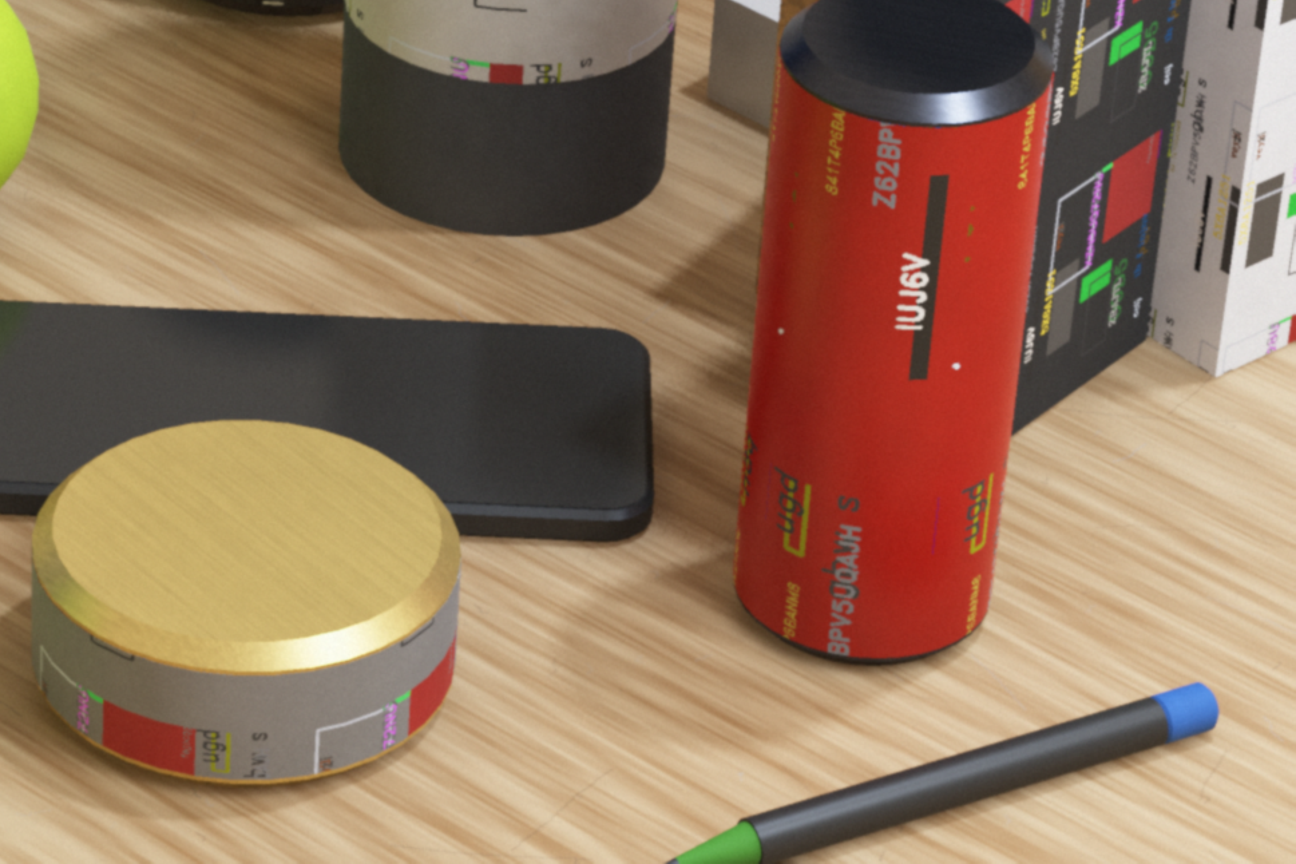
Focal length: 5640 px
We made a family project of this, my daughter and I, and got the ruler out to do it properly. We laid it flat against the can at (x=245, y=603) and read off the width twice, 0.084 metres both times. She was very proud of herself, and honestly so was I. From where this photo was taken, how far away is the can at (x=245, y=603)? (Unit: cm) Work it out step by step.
Actual size ≈ 8.4 cm (from the question)
Opposite edges: (31, 599), (457, 608)
Apparent size = sqrt((457 - 31)^2 + (608 - 599)^2) = 426 px
Depth = focal length * actual size / apparent size = 5640 * 8.4 / 426 = 111.2 cm
